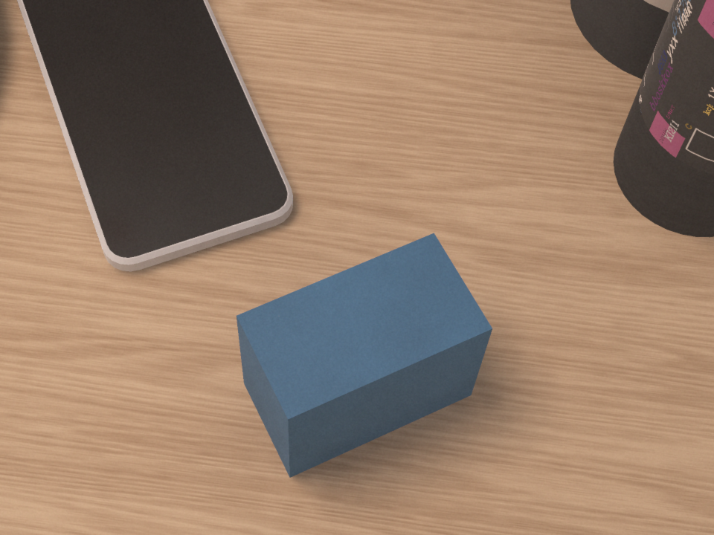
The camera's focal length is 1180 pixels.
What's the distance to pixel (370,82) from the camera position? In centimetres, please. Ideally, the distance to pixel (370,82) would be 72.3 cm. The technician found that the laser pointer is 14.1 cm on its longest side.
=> Roughly 46.9 cm
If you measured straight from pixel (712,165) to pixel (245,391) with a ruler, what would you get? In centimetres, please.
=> Roughly 17.6 cm
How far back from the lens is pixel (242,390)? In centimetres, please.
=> Roughly 40.3 cm
